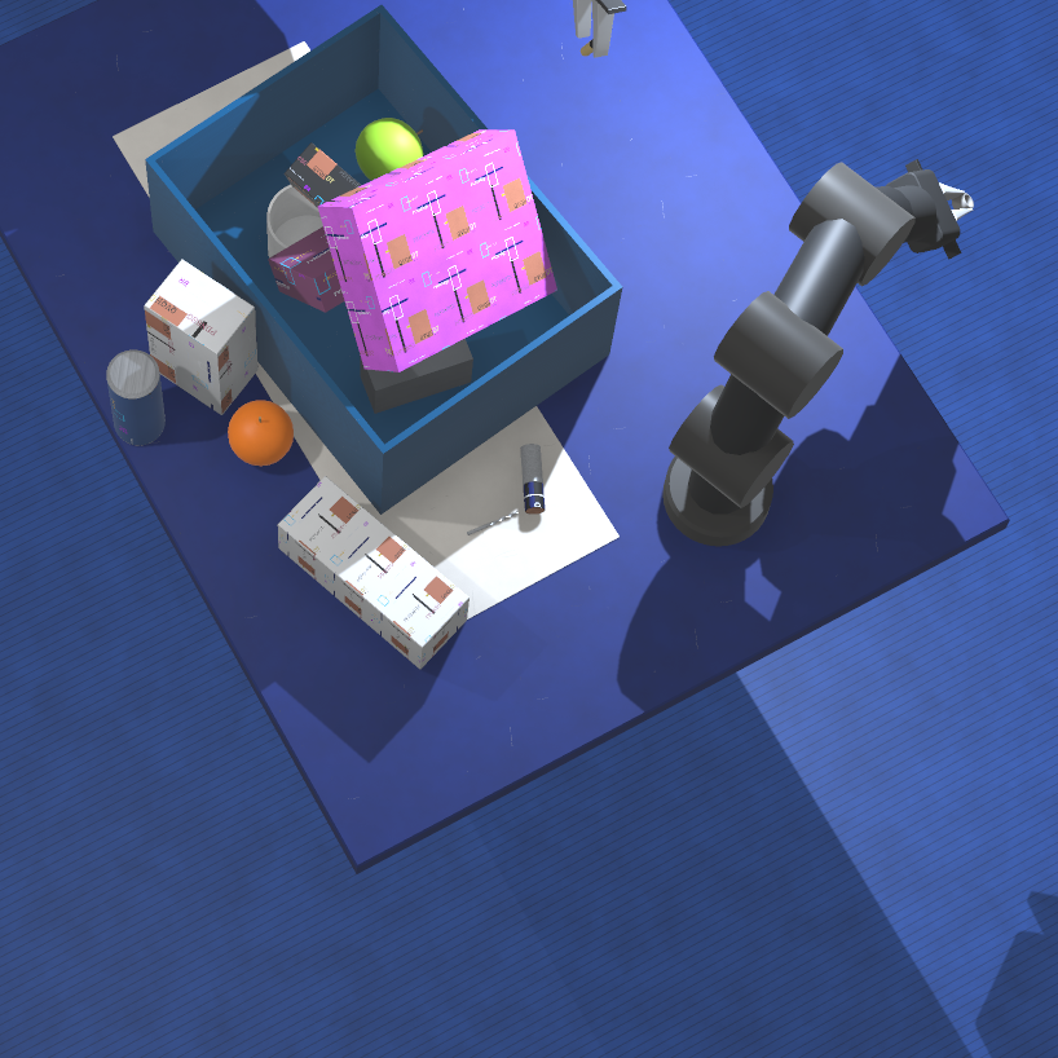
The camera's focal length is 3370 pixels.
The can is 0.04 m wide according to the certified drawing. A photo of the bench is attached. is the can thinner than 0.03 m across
No.
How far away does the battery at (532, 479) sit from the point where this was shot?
About 2.66 m.
